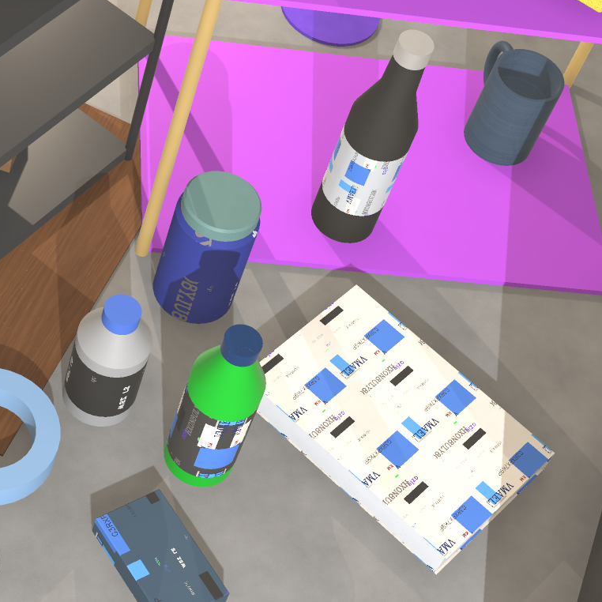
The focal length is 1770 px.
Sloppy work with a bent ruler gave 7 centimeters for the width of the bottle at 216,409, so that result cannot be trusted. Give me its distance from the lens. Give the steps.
True span ≈ 5.8 cm
Opposite edges: (183, 392), (253, 417)
Apparent span = sqrt((253 - 183)^2 + (417 - 392)^2) = 74 px
Distance = focal length * true span / apparent span = 1770 * 5.8 / 74 = 138.7 cm
